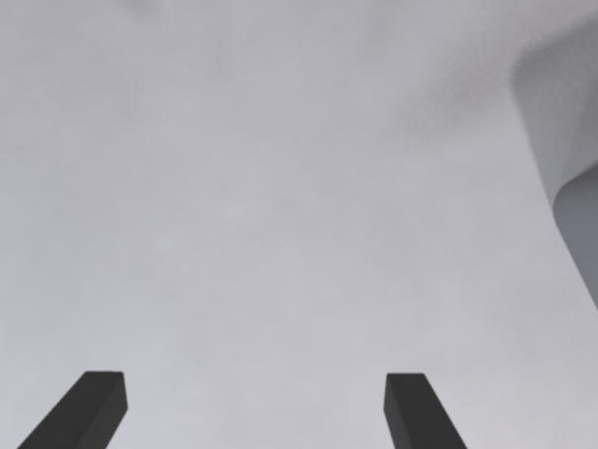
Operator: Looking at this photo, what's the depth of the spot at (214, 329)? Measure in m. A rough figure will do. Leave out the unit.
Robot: 0.22
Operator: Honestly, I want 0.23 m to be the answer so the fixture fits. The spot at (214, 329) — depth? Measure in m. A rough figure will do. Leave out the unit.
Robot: 0.22
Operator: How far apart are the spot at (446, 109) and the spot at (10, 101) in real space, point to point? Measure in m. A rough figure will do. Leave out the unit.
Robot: 0.24
